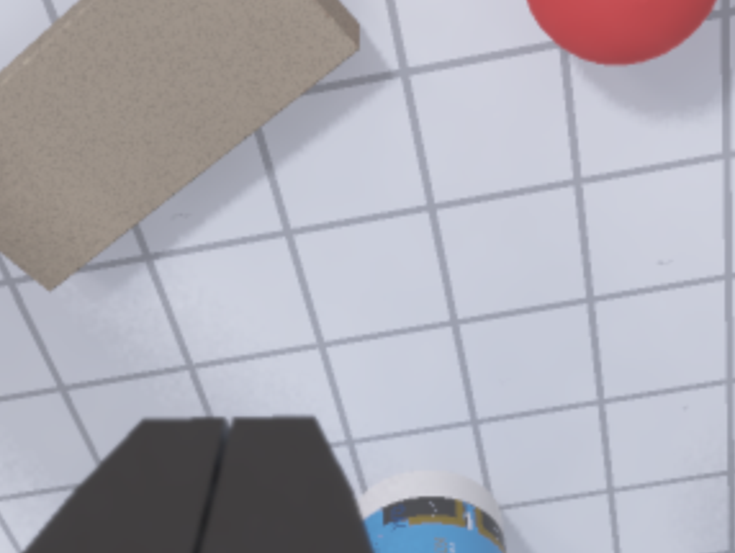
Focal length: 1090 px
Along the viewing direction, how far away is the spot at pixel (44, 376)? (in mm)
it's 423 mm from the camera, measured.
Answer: 423mm from the camera.
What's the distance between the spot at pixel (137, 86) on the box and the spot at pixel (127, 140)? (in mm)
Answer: I get 19mm.
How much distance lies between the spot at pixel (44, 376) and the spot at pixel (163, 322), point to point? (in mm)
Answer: I get 54mm.
